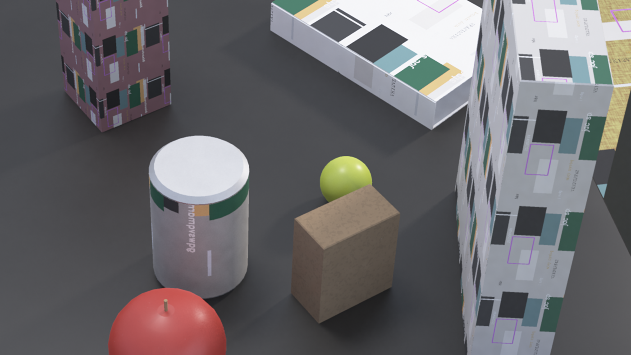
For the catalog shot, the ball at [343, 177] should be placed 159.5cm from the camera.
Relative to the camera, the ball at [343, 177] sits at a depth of 117.3cm.
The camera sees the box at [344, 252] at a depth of 107.1cm.
